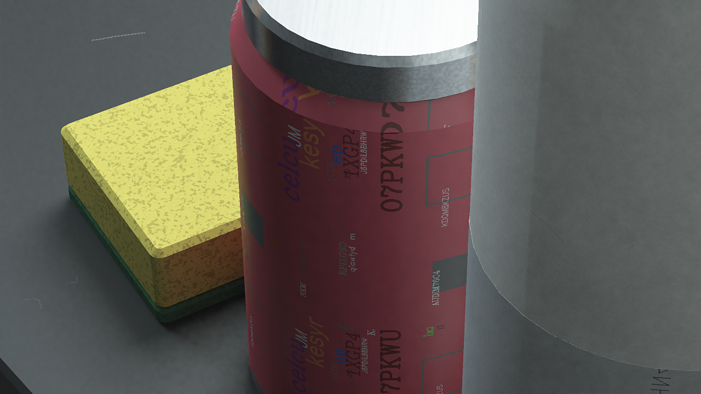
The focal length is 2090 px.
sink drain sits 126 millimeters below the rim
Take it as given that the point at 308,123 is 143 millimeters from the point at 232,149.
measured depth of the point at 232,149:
663 millimeters
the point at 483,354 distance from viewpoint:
459 millimeters
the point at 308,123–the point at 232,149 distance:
143 millimeters
